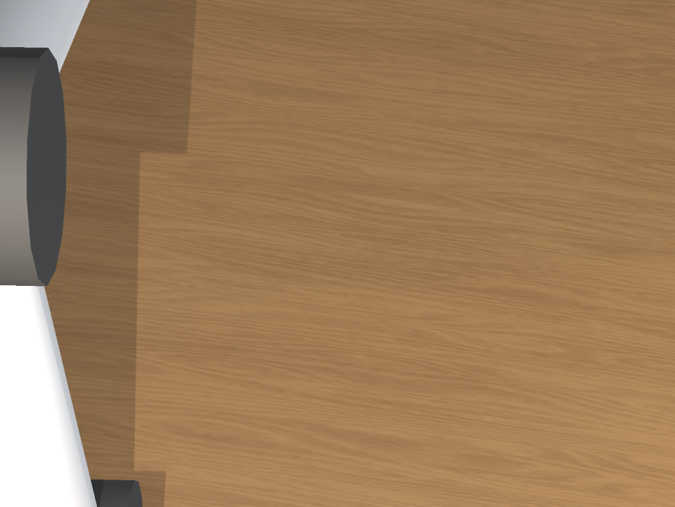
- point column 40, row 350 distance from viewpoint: 87.6 centimeters.
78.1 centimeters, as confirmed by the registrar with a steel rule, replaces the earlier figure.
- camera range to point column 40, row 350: 78.1 centimeters.
